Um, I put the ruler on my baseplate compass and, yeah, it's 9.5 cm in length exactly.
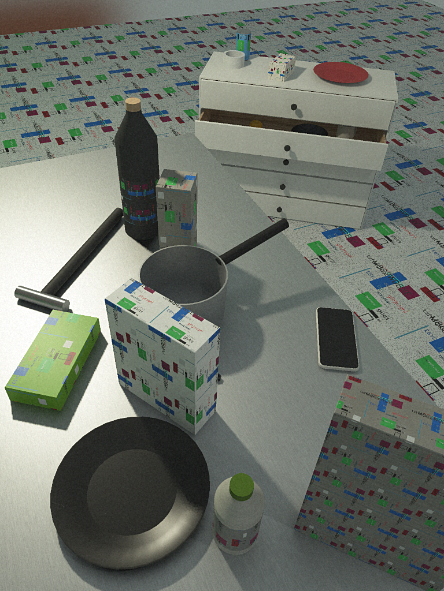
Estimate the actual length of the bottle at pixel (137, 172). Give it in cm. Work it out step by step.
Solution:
Distance from the camera ~ 109.4 cm
Edge pixels: (131, 97), (147, 239)
Size in the image = sqrt((147 - 131)**2 + (239 - 97)**2) = 143 px
Focal length ~ 510 px
Real size = distance from the camera * size in the image / focal length = 109.4 * 143 / 510 = 30.7 cm
